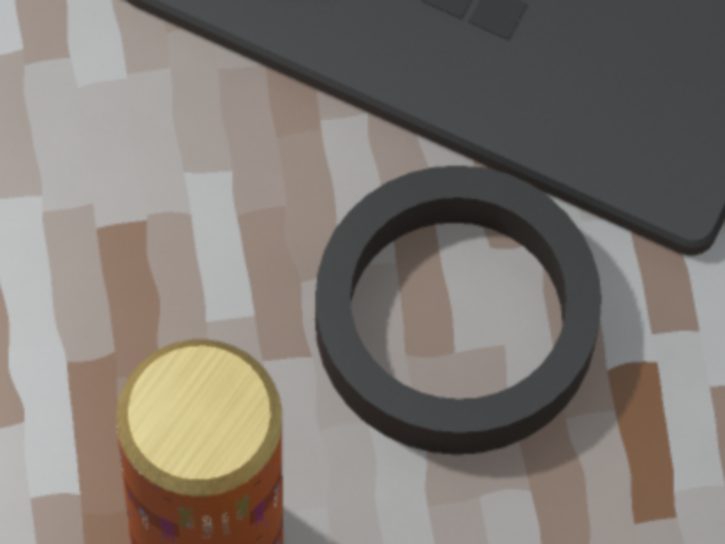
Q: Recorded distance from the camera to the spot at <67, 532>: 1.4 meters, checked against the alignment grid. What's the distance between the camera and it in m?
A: The spot at <67, 532> sits 1.4 meters from the camera.
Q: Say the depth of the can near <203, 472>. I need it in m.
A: The camera sees the can near <203, 472> at a depth of 1.27 meters.
